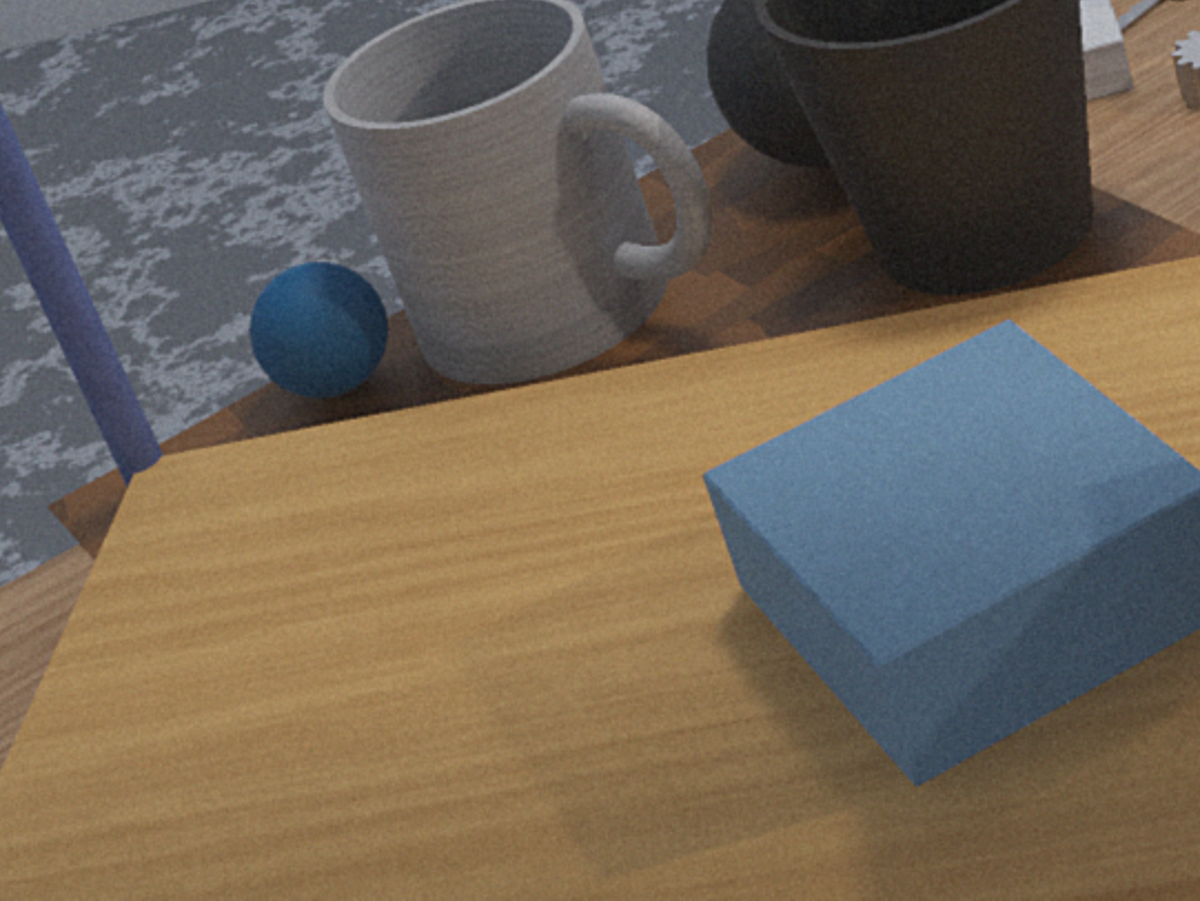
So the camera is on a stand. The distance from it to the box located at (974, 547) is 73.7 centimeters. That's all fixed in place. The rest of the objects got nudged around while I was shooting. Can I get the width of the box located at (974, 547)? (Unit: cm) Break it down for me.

Depth = 73.7 cm (as stated)
Opposite edges: (790, 641), (1156, 437)
Size in the image = √((1156 - 790)² + (641 - 437)²) = 419 px
Focal length ≈ 2790 px
Real size = depth × size in the image / focal length = 73.7 × 419 / 2790 = 11.1 cm
